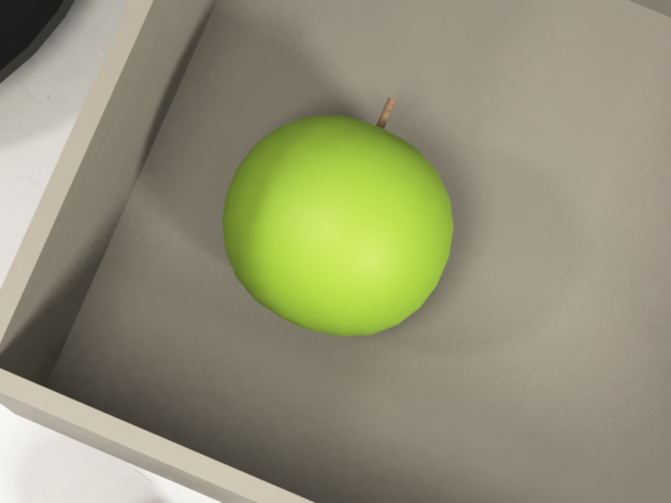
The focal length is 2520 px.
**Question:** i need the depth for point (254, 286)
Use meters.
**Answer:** 0.732 metres

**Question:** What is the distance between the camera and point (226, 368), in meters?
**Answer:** 0.773 metres

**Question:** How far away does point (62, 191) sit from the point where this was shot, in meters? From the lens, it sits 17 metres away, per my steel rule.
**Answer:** Roughly 0.662 metres. The 17 metres figure must have the wrong number or unit.

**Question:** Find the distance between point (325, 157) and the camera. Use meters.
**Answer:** 0.718 metres

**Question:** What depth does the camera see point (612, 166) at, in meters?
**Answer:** 0.783 metres

